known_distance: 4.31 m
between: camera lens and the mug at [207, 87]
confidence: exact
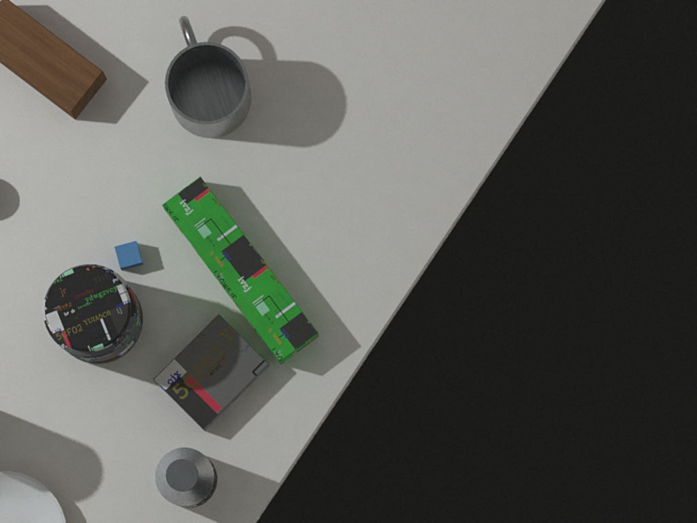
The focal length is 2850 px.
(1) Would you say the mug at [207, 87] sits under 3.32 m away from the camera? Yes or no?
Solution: No.
